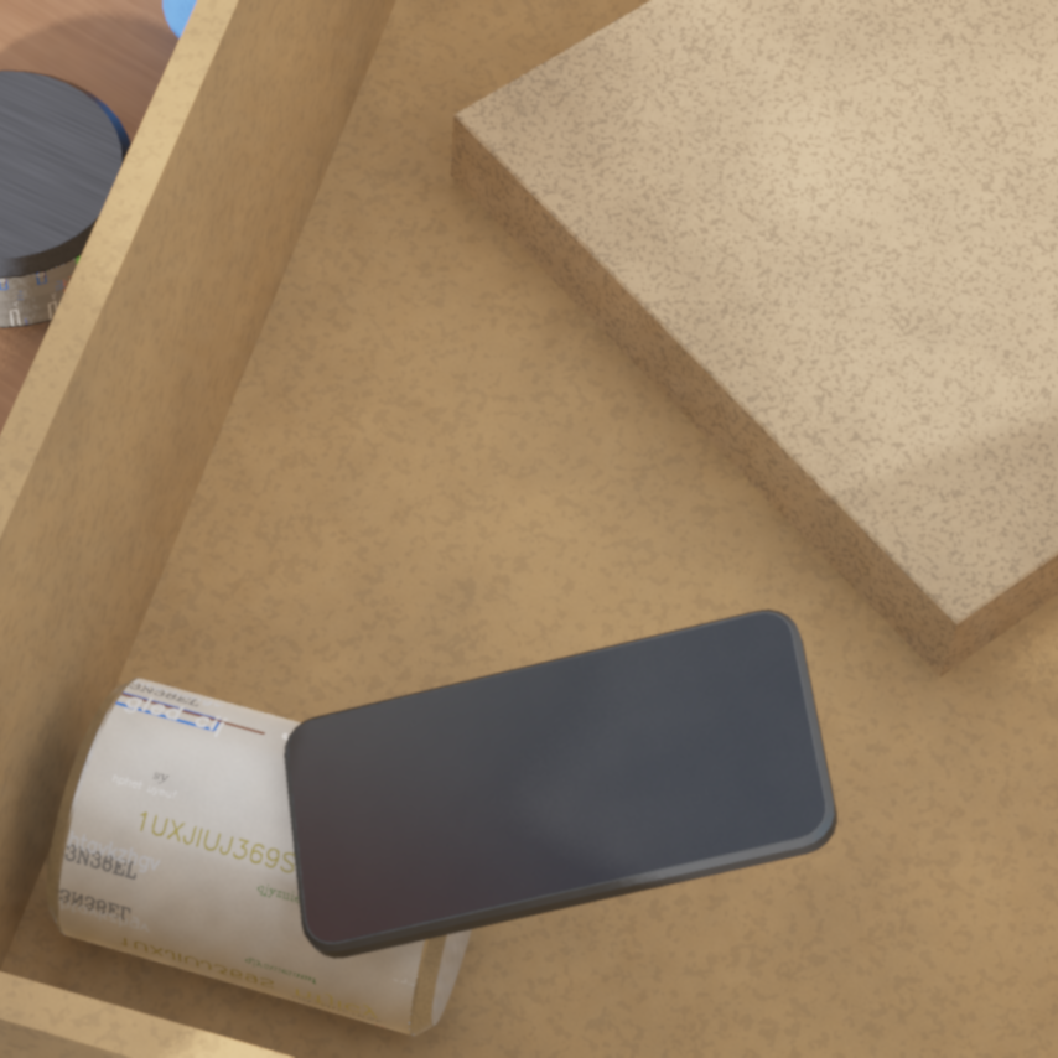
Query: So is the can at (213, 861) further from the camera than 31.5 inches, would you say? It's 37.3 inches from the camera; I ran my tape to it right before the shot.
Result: Yes.
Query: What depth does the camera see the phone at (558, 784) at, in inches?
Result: Roughly 36.2 inches.
